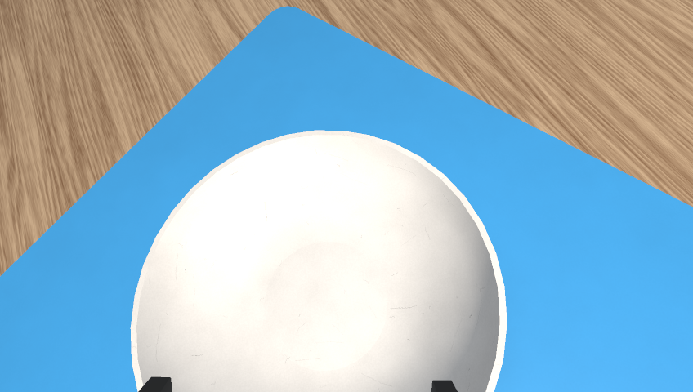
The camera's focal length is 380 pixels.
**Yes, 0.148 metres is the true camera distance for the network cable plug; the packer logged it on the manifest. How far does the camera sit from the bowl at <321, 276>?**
0.223 metres

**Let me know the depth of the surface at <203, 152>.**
0.271 metres

